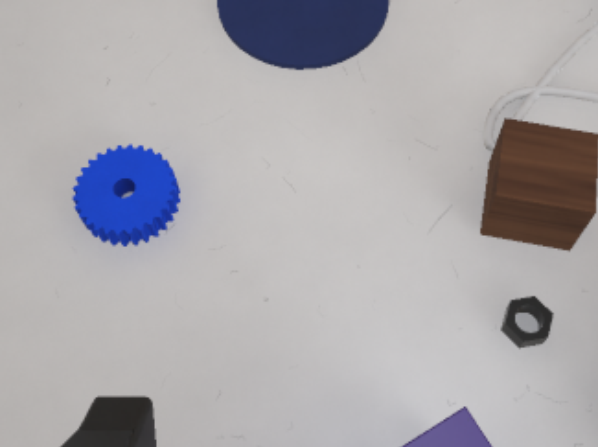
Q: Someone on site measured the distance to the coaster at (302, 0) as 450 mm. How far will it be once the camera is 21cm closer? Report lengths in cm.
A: 24cm
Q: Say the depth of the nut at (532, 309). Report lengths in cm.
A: 36.4cm
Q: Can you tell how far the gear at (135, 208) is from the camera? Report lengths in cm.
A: 38.4cm
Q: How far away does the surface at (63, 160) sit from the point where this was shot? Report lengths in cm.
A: 41.4cm
